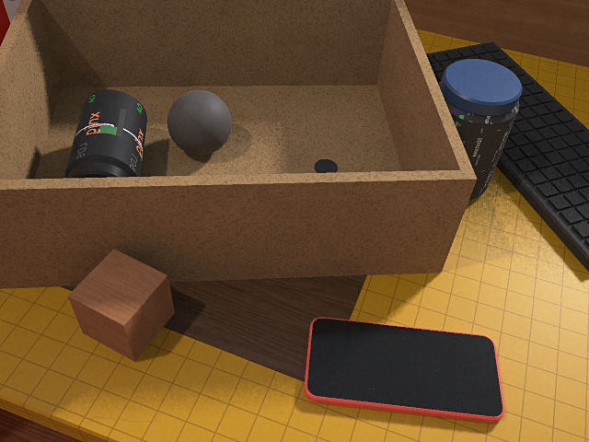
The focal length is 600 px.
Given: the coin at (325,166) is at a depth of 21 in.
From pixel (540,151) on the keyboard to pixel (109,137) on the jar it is 15 in.
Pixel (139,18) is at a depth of 22 in.
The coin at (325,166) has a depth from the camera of 21 in.
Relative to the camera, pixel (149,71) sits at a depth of 23 in.
